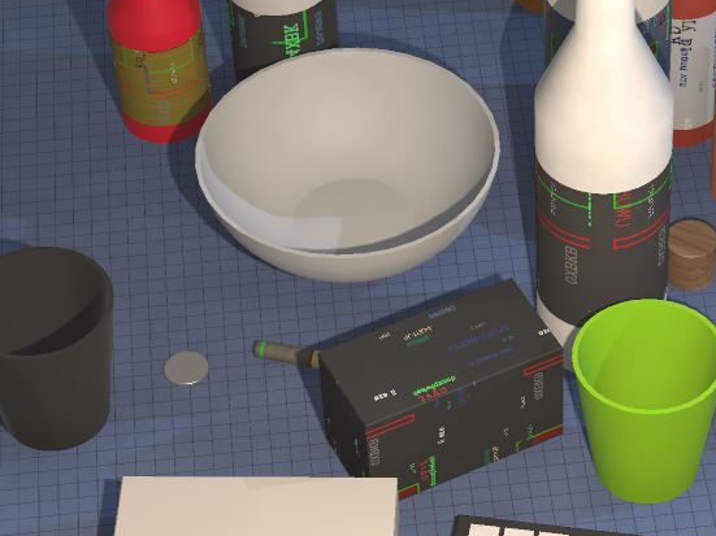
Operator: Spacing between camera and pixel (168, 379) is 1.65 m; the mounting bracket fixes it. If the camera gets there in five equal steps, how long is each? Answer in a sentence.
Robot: That would be 0.33 m.
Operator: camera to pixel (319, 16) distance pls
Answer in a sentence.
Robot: In camera coordinates, pixel (319, 16) has a depth of 1.74 m.
